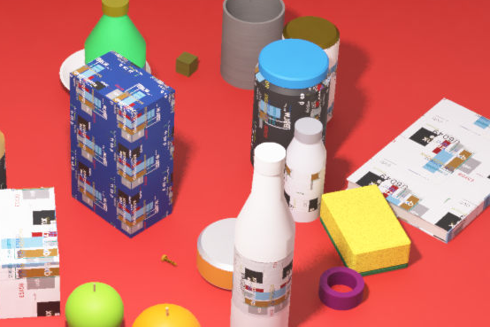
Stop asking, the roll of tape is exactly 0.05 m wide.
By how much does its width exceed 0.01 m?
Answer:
0.04 m
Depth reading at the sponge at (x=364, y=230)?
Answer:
2.21 m
